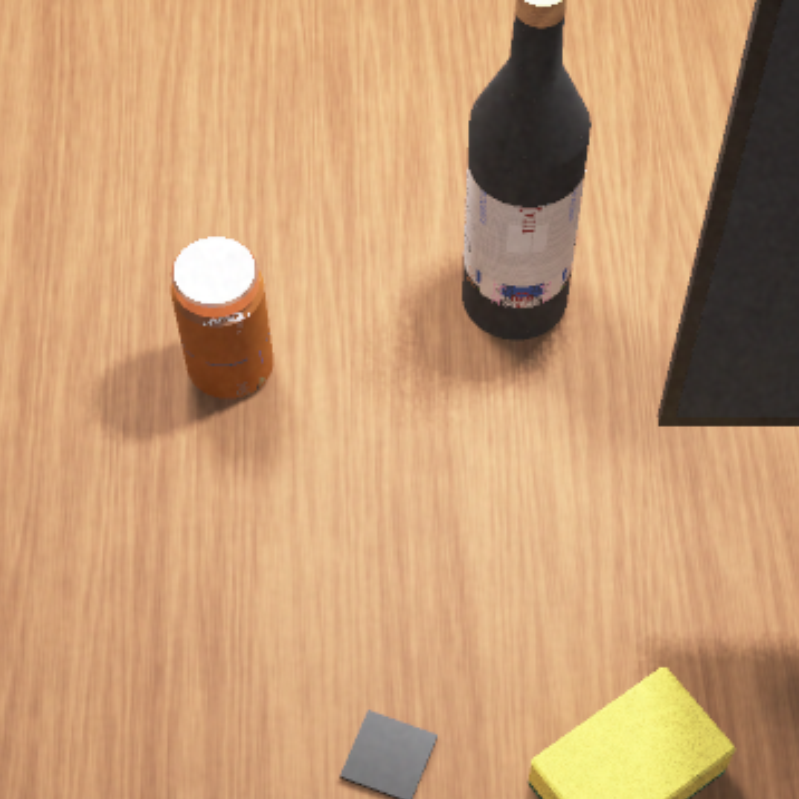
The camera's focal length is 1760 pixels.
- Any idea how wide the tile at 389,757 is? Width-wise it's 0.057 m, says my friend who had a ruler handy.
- 0.057 m
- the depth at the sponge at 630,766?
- 1.309 m
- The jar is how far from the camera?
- 1.399 m
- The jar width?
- 0.071 m
